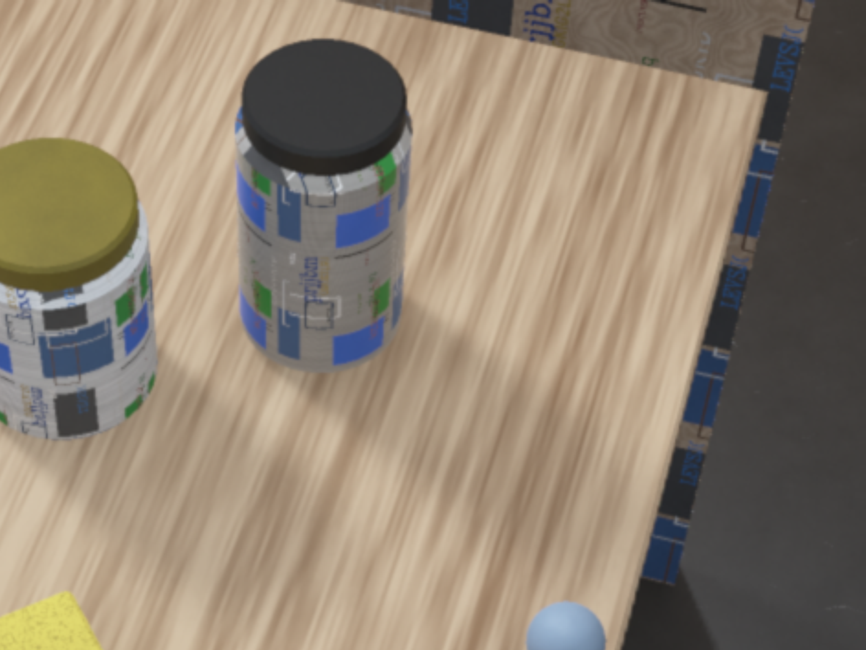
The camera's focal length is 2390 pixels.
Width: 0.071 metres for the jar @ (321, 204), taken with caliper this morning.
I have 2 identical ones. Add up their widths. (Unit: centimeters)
14.2 cm
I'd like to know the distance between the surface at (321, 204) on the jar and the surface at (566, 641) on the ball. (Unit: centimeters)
About 20.4 cm
